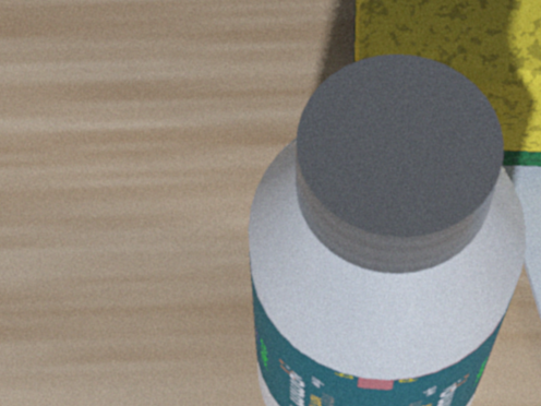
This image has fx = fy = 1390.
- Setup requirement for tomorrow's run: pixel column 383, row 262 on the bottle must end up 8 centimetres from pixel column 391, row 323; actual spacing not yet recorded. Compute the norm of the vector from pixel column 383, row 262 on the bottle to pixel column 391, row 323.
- ~1.4 centimetres
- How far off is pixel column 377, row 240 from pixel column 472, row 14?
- ~9.4 centimetres
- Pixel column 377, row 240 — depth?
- ~19.7 centimetres
